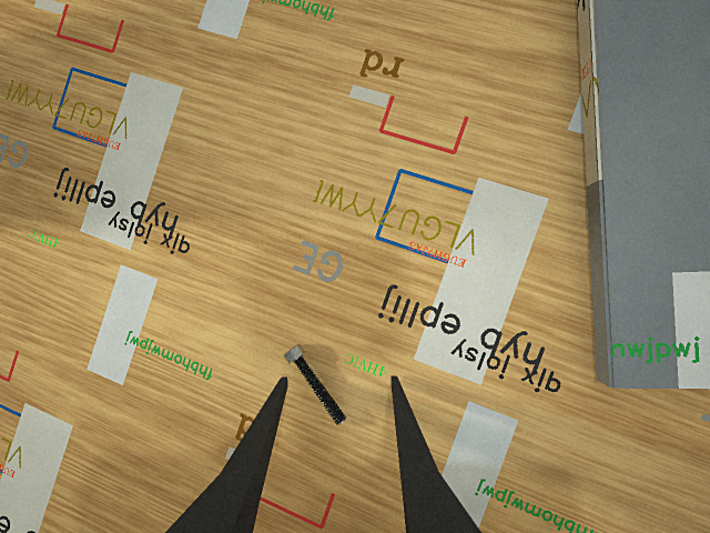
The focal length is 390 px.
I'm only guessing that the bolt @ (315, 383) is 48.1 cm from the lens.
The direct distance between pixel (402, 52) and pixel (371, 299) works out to 9.4 cm.
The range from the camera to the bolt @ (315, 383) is 14.6 cm.
